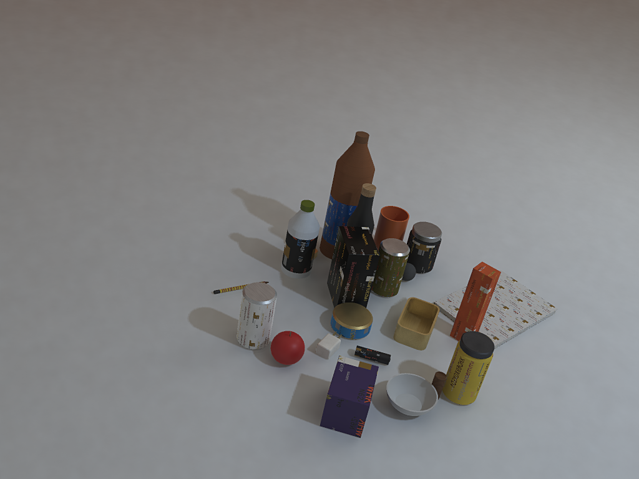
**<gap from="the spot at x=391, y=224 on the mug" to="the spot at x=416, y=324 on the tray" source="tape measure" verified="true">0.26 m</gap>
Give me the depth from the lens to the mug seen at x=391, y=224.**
1.72 m.

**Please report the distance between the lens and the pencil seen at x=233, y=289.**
1.57 m.

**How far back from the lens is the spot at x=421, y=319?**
1.6 m.

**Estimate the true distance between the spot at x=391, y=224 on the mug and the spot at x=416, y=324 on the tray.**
0.26 m.

